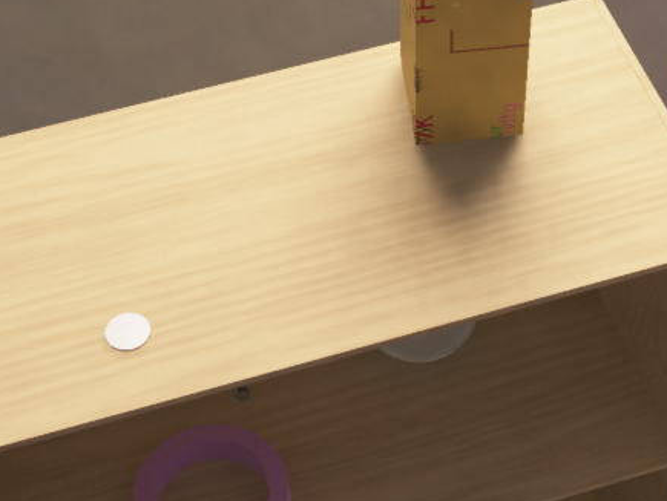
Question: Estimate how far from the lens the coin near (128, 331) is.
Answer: I'd estimate 899mm.

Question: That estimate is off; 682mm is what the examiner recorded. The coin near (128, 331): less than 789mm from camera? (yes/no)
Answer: Yes.

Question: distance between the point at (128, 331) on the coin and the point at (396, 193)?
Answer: 131mm

